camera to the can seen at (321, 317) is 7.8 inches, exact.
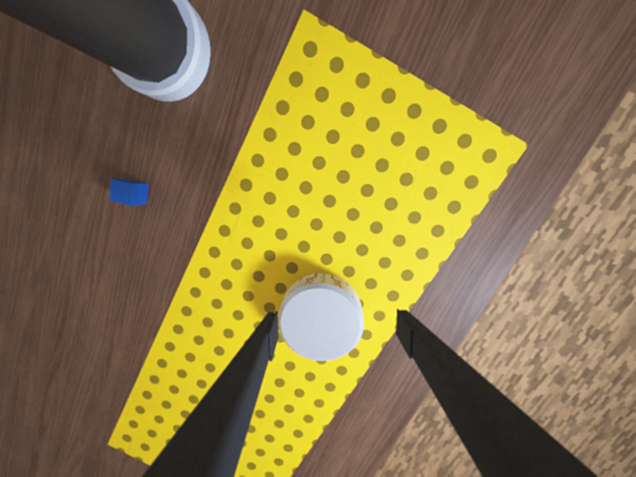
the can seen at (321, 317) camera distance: 7.8 inches
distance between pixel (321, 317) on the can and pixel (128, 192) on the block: 7.1 inches
